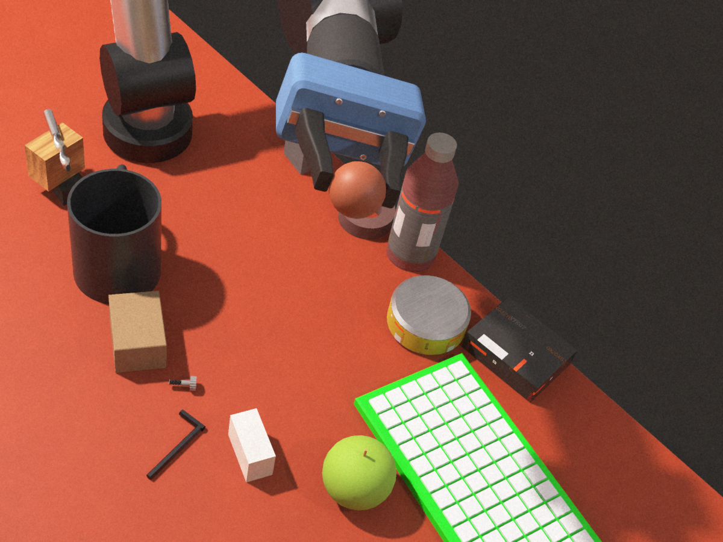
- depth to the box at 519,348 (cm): 111
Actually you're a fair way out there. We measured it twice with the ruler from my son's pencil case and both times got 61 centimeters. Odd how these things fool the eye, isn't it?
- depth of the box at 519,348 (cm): 61
